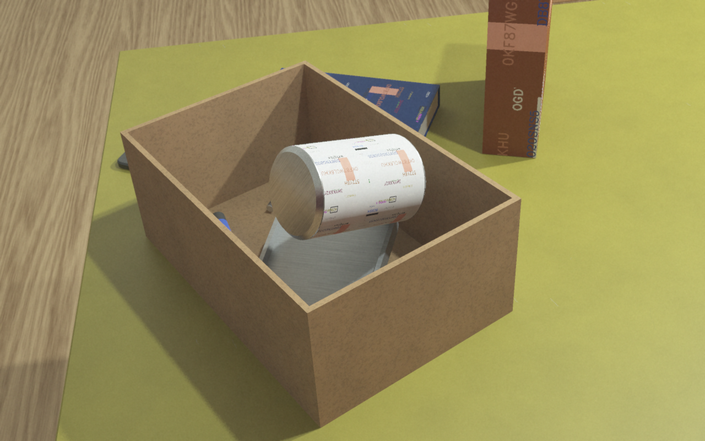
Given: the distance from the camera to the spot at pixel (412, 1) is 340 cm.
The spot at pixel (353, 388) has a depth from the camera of 78.3 cm.
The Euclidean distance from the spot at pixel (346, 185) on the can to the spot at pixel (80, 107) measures 231.4 cm.
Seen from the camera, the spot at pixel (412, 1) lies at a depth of 340 cm.
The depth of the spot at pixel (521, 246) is 95.9 cm.
